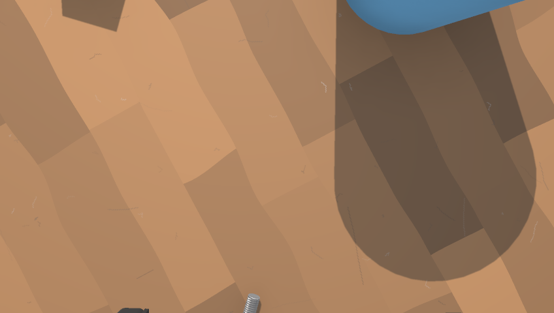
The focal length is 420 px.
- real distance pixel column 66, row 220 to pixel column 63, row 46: 8 cm
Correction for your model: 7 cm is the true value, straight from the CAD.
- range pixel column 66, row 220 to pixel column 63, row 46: 7 cm
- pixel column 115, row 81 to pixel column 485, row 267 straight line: 17 cm
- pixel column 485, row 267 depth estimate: 17 cm
